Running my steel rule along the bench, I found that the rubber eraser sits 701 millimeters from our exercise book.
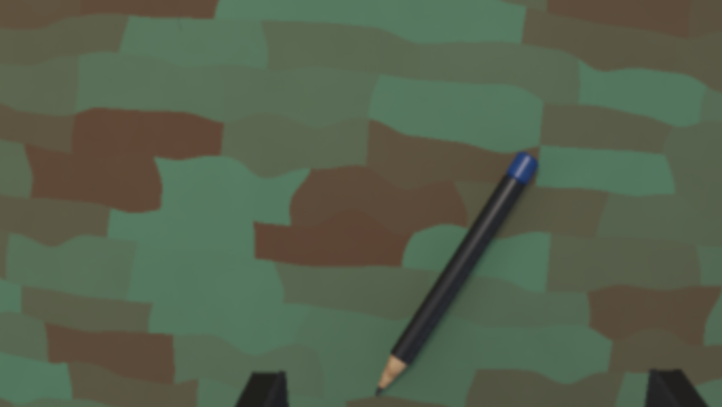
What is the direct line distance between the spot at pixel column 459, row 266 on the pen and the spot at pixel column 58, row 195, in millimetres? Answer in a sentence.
Measured in 3D, the distance from the spot at pixel column 459, row 266 on the pen to the spot at pixel column 58, row 195 is 150 millimeters.
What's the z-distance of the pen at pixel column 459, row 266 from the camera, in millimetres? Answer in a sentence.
Seen from the camera, the pen at pixel column 459, row 266 lies at a depth of 229 millimeters.
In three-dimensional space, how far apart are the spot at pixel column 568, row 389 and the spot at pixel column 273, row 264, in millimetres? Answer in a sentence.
Between the spot at pixel column 568, row 389 and the spot at pixel column 273, row 264, the distance is 117 millimeters.
